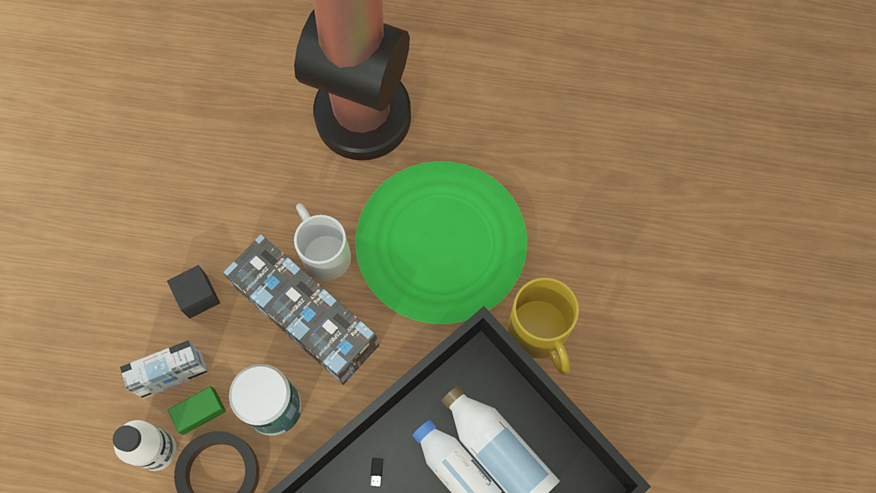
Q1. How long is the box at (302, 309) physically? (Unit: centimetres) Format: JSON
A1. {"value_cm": 21.4}

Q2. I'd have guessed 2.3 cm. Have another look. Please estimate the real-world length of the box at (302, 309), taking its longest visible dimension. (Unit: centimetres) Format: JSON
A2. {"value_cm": 21.4}

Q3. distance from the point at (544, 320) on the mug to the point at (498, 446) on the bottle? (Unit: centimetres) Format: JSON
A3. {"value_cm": 19.7}

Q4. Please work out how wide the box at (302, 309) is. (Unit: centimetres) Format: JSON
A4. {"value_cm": 7.4}

